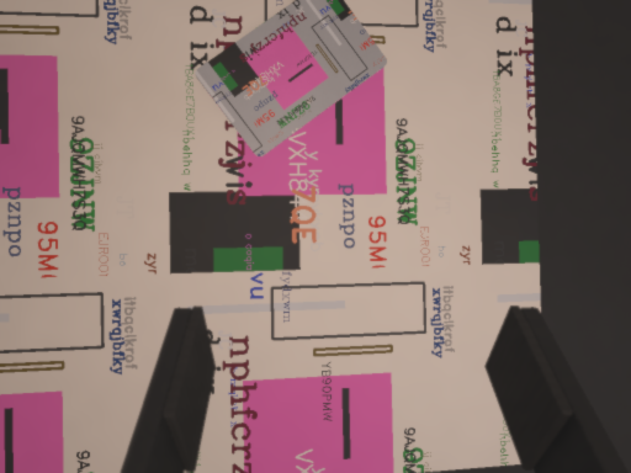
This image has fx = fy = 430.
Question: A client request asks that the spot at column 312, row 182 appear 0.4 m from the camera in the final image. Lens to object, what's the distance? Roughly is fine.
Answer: Around 0.22 m

